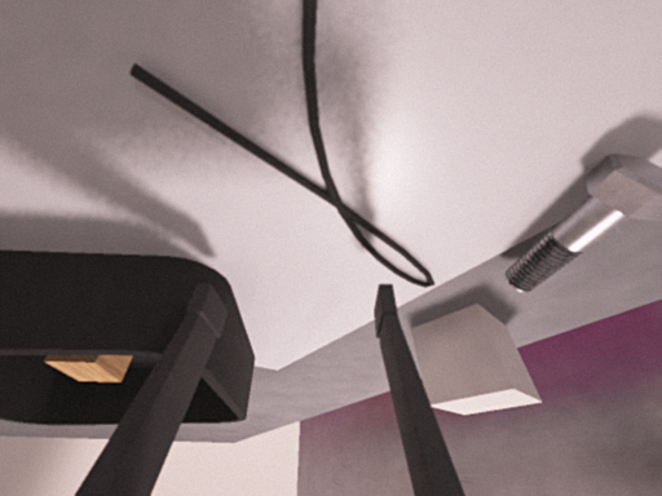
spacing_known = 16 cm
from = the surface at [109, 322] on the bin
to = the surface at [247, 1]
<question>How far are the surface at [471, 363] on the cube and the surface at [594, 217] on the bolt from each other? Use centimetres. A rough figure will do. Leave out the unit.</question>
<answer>14</answer>
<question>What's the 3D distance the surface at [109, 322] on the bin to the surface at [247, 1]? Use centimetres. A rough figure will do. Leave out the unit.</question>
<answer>16</answer>
